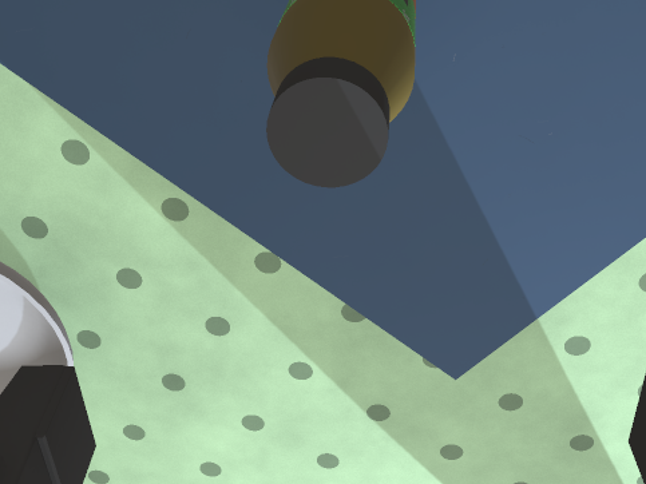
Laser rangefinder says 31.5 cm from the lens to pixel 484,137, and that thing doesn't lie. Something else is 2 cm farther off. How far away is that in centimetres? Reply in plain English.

That comes to 33.5 cm.

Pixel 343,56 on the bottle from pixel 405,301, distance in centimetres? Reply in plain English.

Pixel 343,56 on the bottle and pixel 405,301 are 19.7 cm apart.

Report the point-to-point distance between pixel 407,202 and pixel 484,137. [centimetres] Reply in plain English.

The 3D distance between pixel 407,202 and pixel 484,137 comes to 4.4 cm.

